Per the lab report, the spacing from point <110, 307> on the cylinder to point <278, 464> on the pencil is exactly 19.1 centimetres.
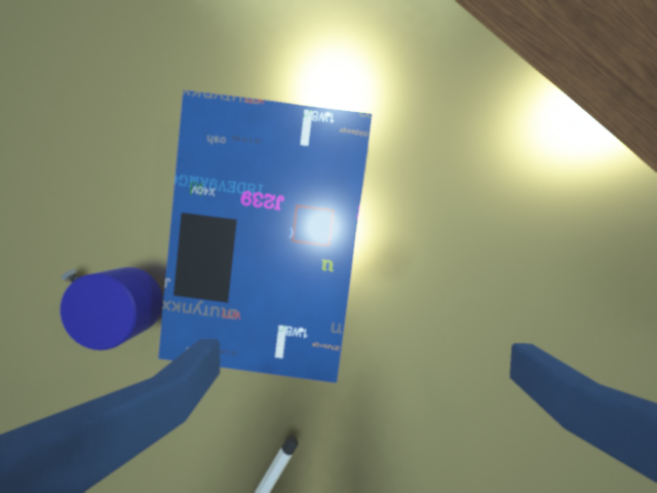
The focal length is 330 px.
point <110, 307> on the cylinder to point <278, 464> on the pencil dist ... 19.1 centimetres
